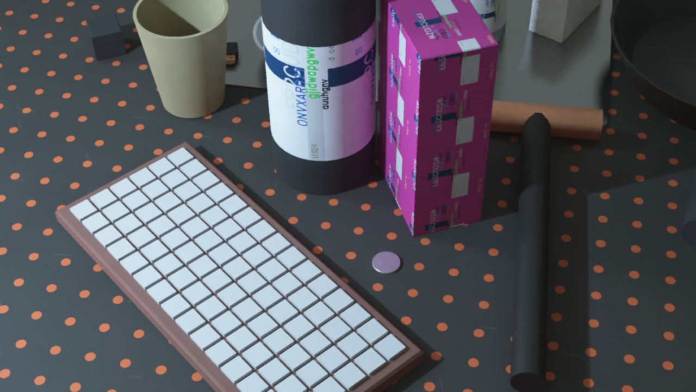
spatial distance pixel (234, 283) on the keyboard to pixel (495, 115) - 28.2 cm
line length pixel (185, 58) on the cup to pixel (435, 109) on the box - 24.9 cm
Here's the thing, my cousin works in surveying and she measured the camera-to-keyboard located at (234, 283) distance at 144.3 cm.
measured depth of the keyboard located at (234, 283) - 144.3 cm
